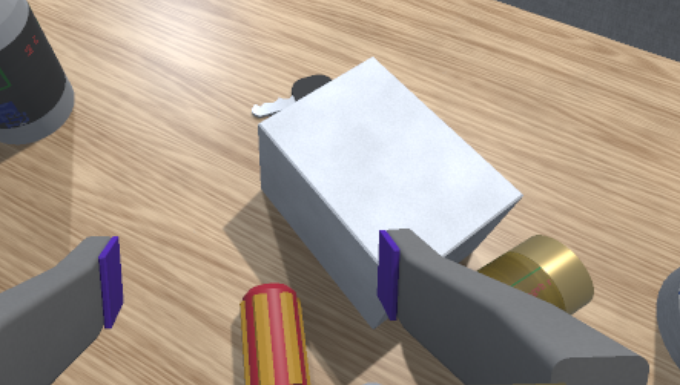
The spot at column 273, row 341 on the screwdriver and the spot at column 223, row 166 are 9.8 centimeters apart.
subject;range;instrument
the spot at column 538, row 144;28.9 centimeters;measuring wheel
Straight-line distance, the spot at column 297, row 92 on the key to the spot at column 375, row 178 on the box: 10.4 centimeters.
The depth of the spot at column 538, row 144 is 28.9 centimeters.
